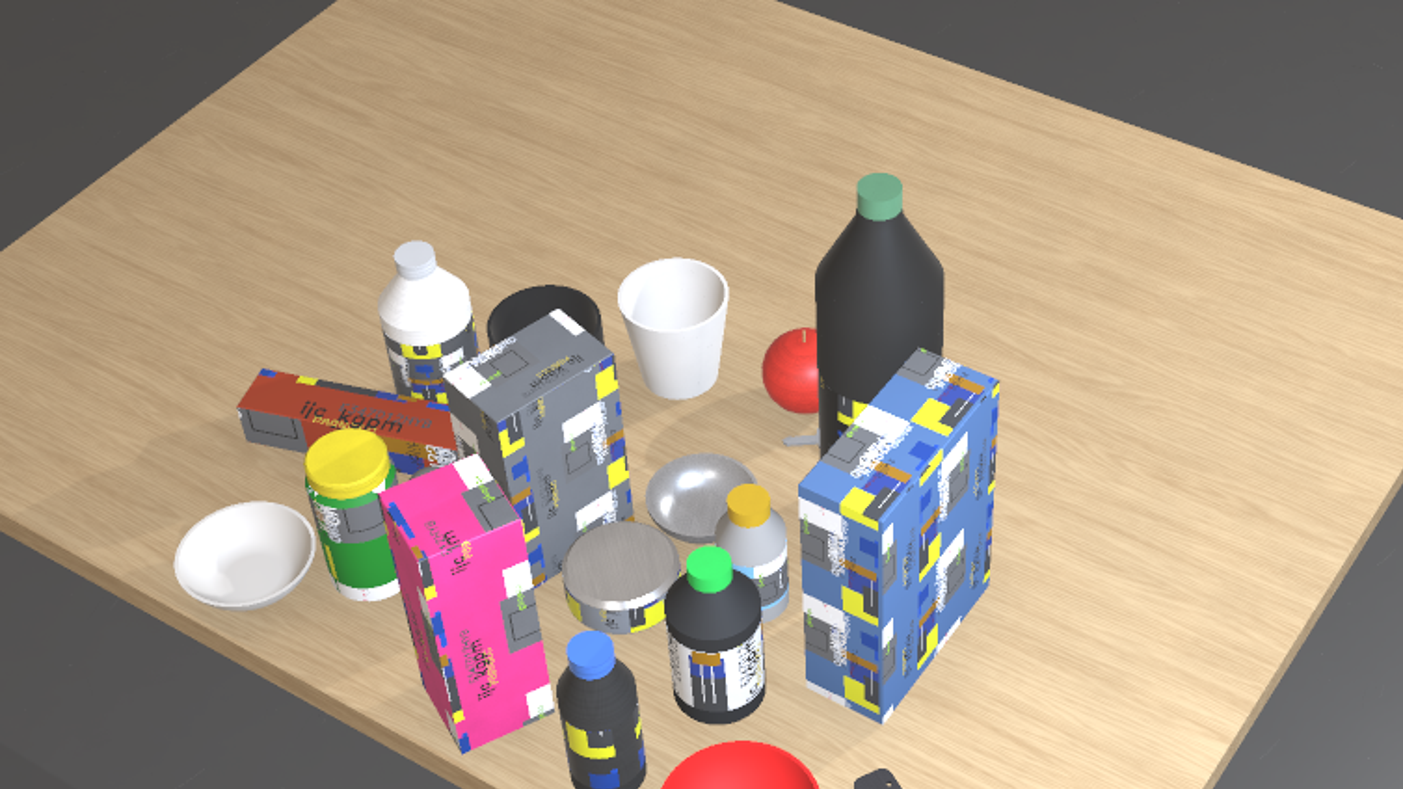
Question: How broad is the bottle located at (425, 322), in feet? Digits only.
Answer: 0.2

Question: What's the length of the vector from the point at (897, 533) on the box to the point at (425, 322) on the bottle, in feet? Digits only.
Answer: 1.5

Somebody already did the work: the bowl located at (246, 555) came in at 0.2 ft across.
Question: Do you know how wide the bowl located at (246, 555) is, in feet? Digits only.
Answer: 0.2

